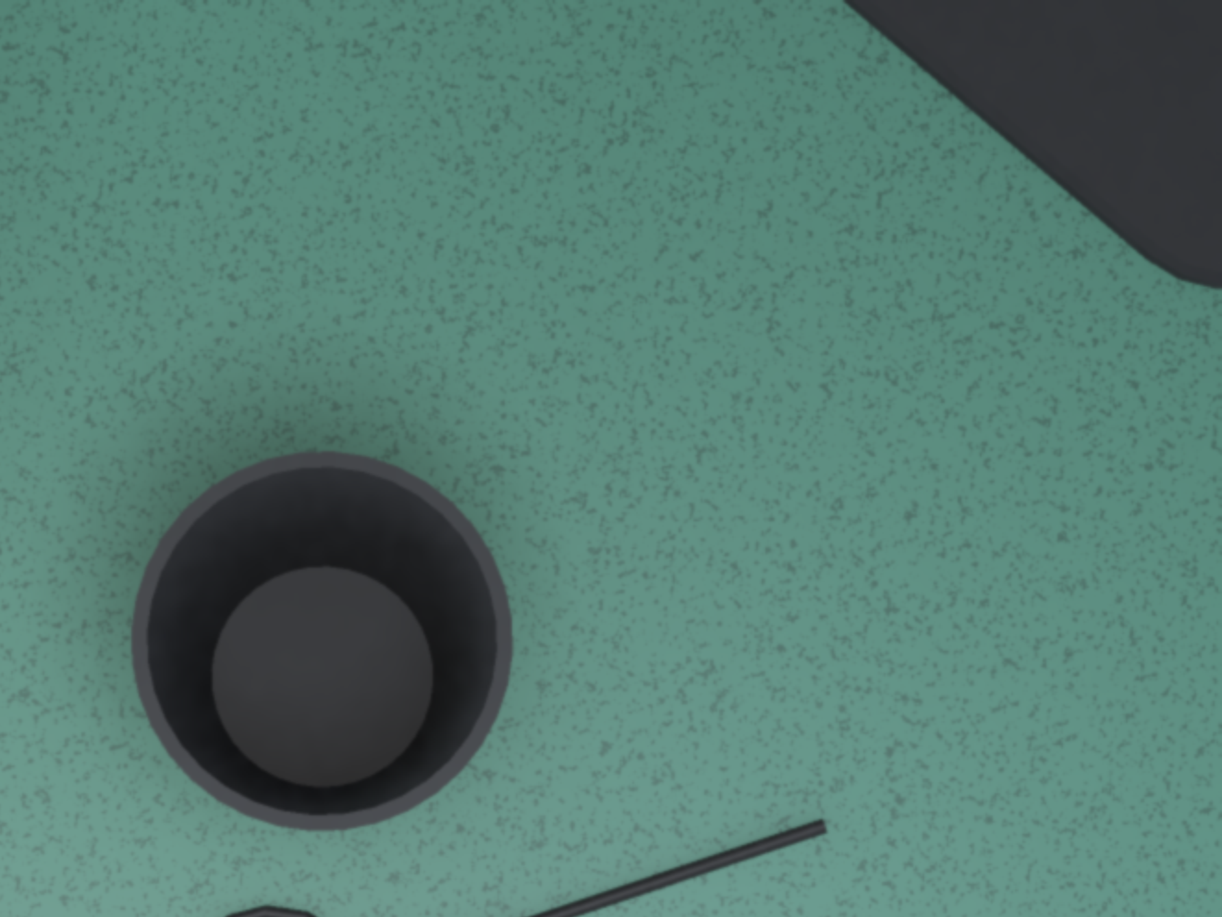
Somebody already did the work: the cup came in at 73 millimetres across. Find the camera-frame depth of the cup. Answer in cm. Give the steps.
Actual span ~ 7.3 cm, as given
Edges: (141, 580), (501, 700)
Apparent span = sqrt((501 - 141)**2 + (700 - 580)**2) = 379 px
Focal length ~ 5620 px
Distance from the camera = focal length * actual span / apparent span = 5620 * 7.3 / 379 = 108.2 cm
